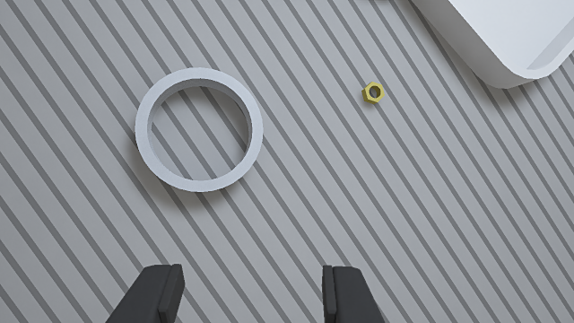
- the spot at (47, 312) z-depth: 29.5 cm.
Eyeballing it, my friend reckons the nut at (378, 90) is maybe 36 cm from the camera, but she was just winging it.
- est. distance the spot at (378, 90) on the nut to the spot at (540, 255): 21.7 cm.
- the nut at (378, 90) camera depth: 35.5 cm.
